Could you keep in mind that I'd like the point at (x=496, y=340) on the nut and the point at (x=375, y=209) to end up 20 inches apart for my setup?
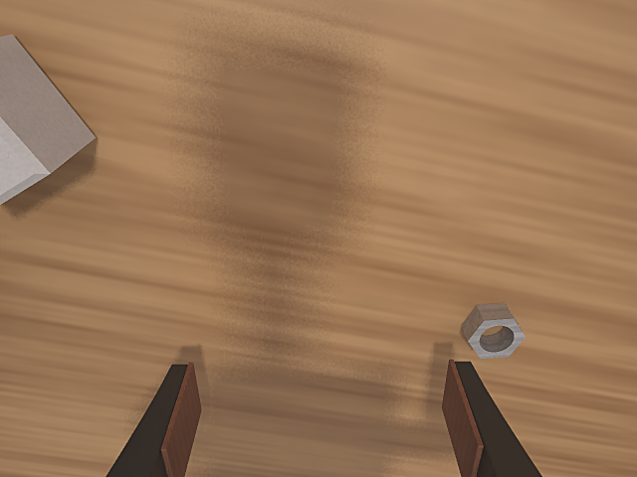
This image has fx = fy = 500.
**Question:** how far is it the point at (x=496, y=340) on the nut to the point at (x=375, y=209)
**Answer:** Approx. 2 inches.

